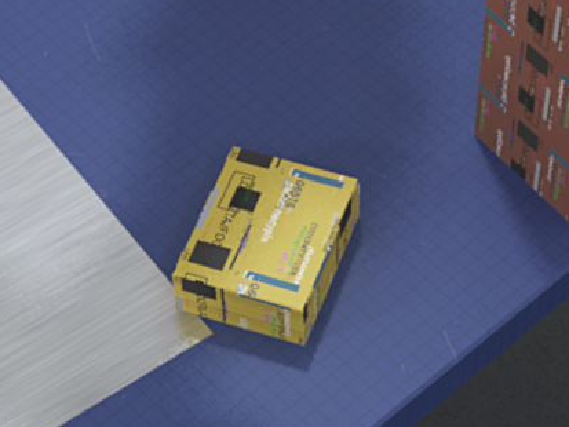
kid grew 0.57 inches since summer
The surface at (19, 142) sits 39.5 inches from the camera.
